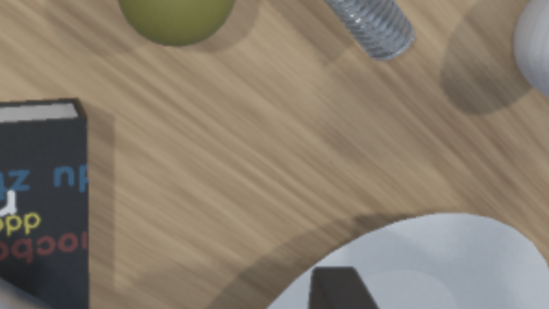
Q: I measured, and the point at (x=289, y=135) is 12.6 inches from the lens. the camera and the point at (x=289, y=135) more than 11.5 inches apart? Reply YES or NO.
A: YES.
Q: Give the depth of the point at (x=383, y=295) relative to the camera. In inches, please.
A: 15.5 inches.
